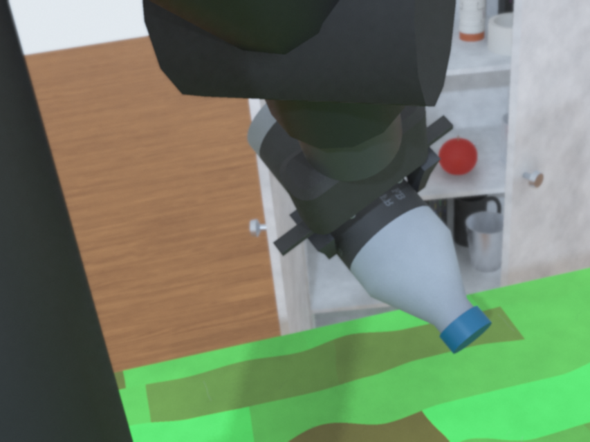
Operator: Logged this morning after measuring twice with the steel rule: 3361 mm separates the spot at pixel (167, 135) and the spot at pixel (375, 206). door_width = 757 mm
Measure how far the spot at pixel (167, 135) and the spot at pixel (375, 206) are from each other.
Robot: 3361 mm
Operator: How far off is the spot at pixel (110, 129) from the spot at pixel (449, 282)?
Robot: 3599 mm
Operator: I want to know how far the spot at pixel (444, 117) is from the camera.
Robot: 585 mm
